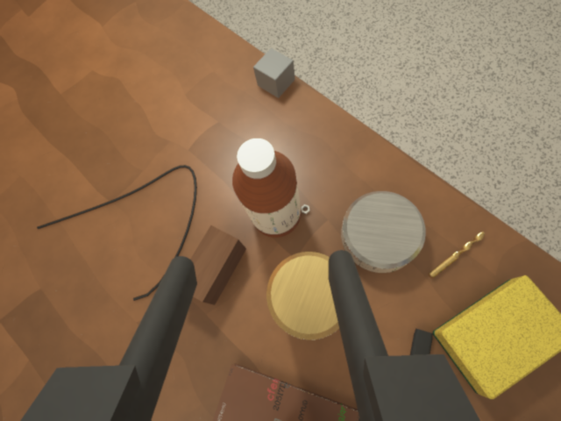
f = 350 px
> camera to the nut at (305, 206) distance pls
410 millimetres
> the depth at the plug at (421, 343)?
346 millimetres
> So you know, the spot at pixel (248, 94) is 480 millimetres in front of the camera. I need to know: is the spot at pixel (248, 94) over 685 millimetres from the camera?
no
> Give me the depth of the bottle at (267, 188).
297 millimetres
